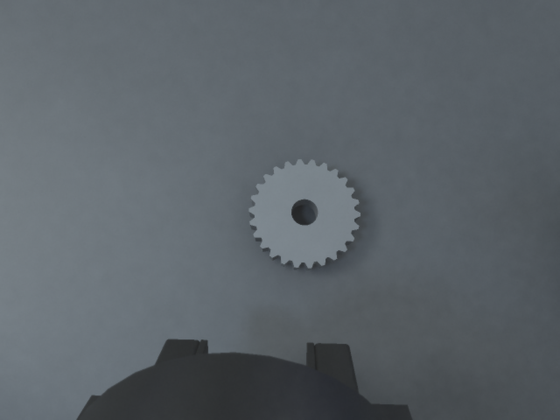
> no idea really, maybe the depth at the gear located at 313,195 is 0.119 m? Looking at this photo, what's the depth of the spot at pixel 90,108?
0.217 m.
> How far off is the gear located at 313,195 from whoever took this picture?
0.197 m.
